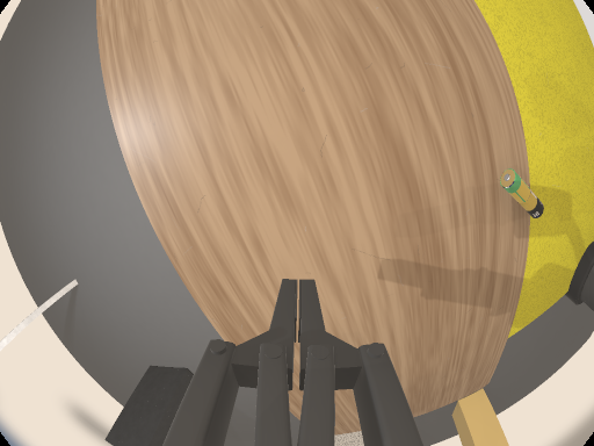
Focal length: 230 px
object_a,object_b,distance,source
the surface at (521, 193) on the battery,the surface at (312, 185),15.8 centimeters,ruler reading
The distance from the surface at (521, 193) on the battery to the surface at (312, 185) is 15.8 centimeters.
